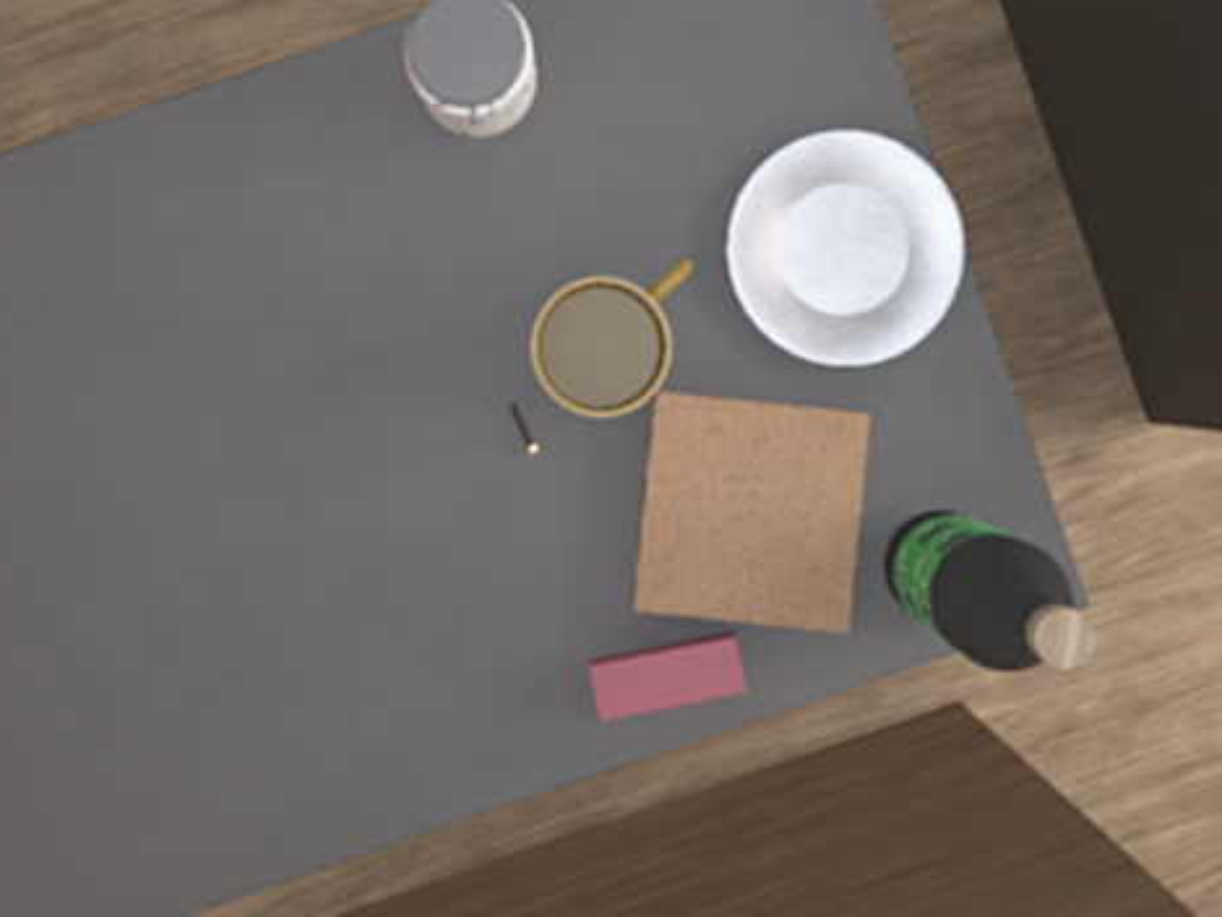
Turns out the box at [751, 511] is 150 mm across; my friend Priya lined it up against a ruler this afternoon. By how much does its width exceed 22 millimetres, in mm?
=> That would be 128 millimetres.
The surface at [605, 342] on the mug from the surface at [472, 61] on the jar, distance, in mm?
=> Straight line: 241 millimetres.
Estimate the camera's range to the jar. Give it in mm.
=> That's 1104 millimetres.
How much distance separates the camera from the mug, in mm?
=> 1231 millimetres from the camera.
